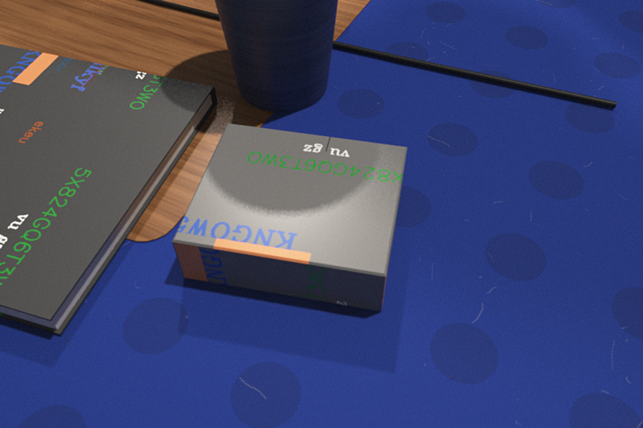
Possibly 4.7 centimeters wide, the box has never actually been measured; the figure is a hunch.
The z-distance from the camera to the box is 24.3 centimeters.
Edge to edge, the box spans 8.4 centimeters.
